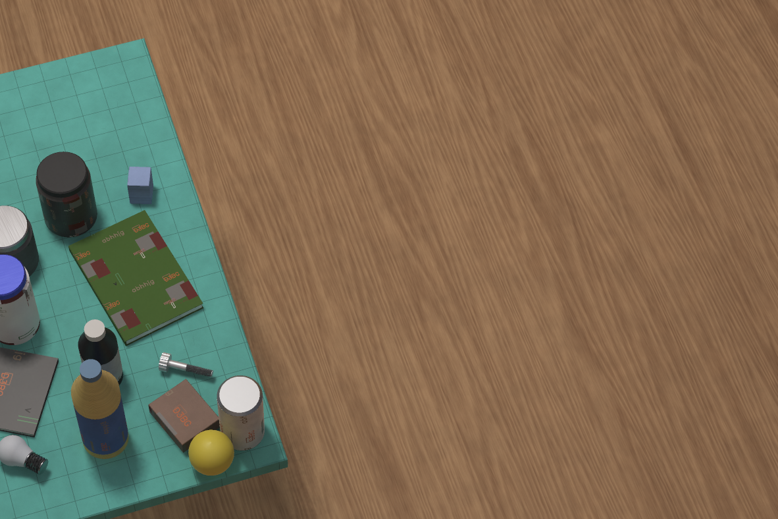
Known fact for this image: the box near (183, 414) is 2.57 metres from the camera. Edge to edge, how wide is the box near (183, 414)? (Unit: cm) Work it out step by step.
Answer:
Distance = 257.0 cm, as given
Edges: (165, 431), (202, 400)
Size in the image = sqrt((202 - 165)^2 + (431 - 400)^2) = 48 px
Focal length ≈ 1890 px
True size = distance * size in the image / focal length = 257.0 * 48 / 1890 = 6.5 cm
